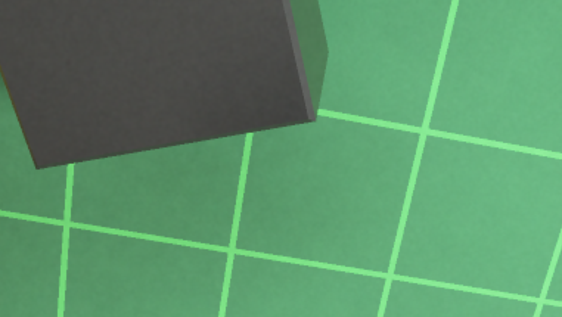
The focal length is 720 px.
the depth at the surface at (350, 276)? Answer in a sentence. Seen from the camera, the surface at (350, 276) lies at a depth of 193 mm.
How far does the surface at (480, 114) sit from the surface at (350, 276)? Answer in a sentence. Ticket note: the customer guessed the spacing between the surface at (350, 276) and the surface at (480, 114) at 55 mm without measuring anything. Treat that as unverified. The direct distance between the surface at (350, 276) and the surface at (480, 114) works out to 56 mm.
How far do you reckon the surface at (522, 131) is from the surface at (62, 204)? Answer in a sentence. Measured point to point, the surface at (522, 131) and the surface at (62, 204) are 117 mm apart.
